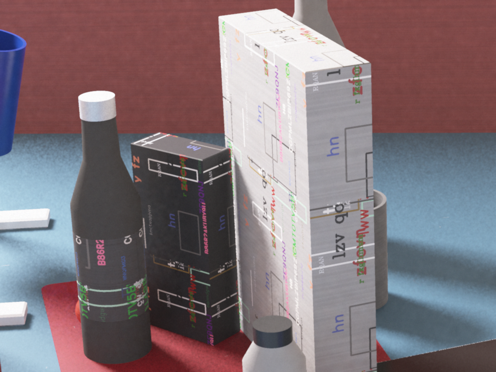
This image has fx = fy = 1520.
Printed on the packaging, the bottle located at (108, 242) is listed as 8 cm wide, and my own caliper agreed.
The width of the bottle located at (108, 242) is 8 cm.
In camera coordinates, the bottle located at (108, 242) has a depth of 172 cm.
